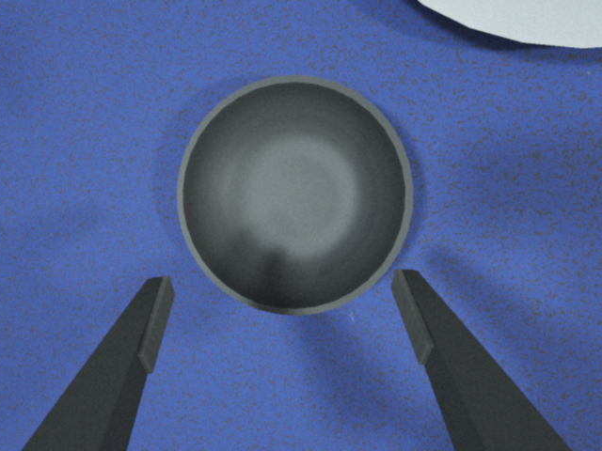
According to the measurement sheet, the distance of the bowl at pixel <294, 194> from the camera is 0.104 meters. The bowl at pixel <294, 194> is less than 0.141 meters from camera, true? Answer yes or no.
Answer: yes
